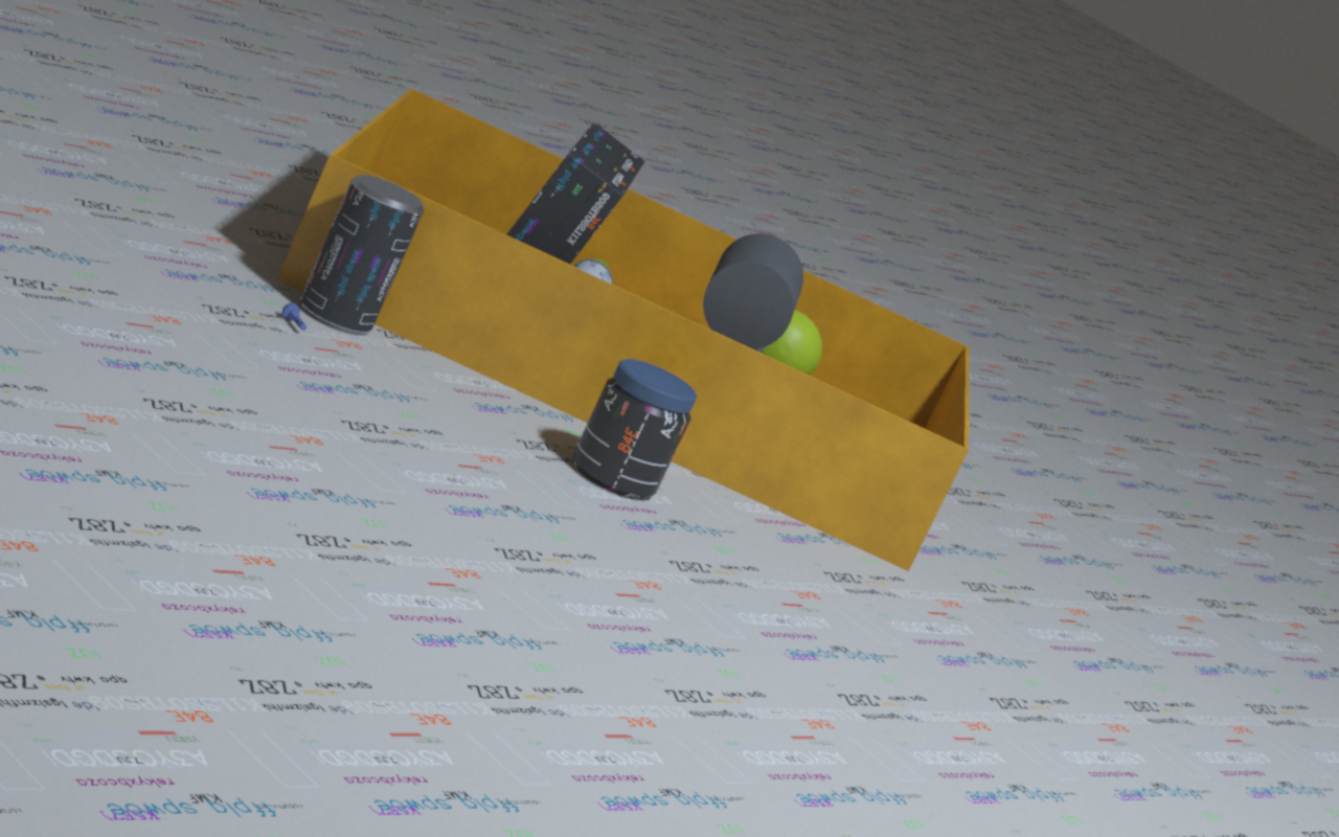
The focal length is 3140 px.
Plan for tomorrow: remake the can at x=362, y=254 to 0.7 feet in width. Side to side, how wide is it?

Roughly 0.2 feet

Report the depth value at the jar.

Roughly 8.3 feet

